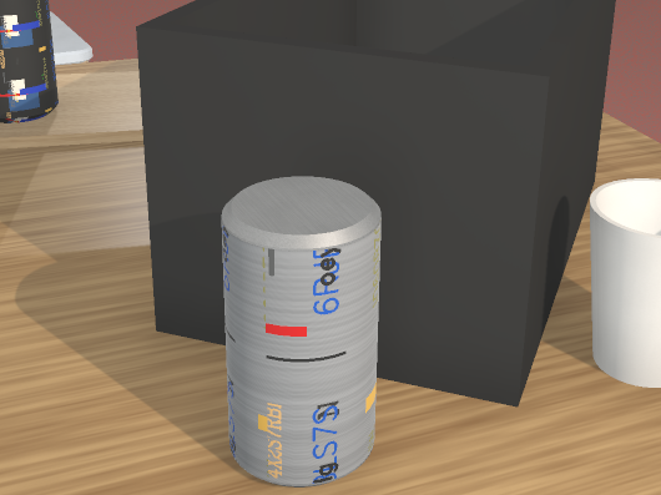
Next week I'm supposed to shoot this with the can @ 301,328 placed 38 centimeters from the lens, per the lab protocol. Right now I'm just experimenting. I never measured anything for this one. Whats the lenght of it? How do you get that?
Distance ≈ 43.5 cm
Edge pixels: (301, 176), (301, 486)
Size in pixels = 486 - 176 = 310 px
Focal length ≈ 1010 px
Physical size = distance · size in pixels / focal length = 43.5 · 310 / 1010 = 13.4 cm
